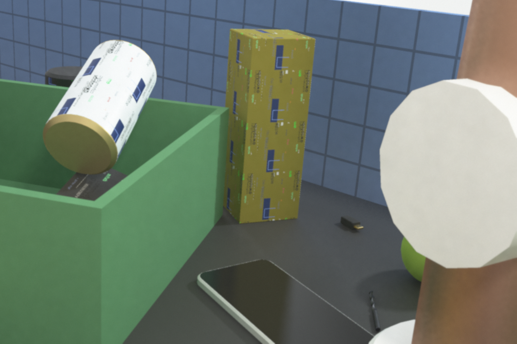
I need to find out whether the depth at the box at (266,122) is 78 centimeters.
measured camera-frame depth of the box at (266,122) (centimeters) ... 69.3
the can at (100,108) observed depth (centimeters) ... 56.4
